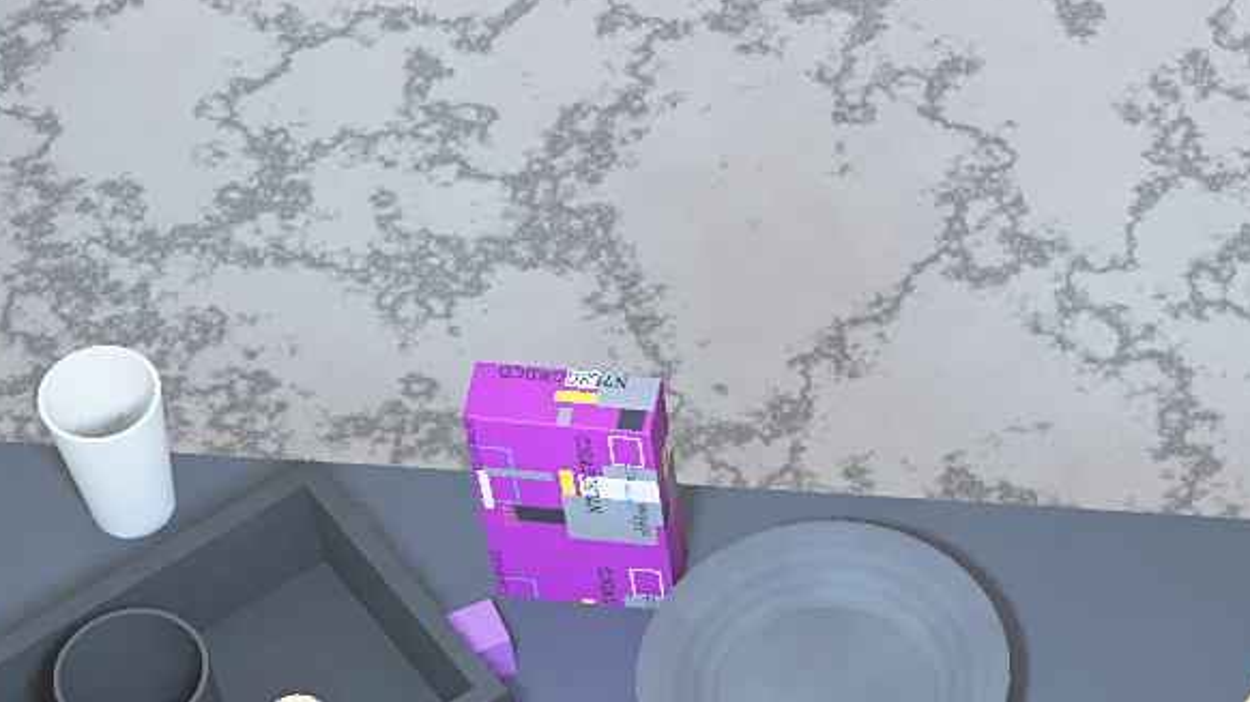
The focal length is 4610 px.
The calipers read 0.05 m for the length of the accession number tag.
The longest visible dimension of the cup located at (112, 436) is 0.11 m.
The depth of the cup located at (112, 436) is 2.57 m.
